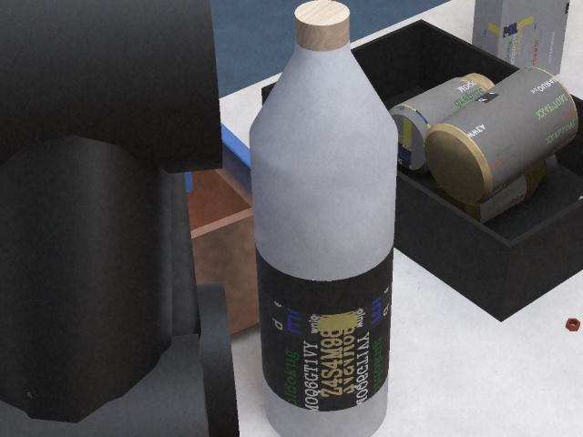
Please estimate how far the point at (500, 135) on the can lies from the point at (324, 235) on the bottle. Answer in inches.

~10.5 inches

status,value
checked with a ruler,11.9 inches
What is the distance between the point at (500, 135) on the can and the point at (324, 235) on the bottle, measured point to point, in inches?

11.9 inches

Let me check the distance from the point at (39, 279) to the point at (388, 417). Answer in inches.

~21.2 inches

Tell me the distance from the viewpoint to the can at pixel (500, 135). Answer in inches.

~38.2 inches

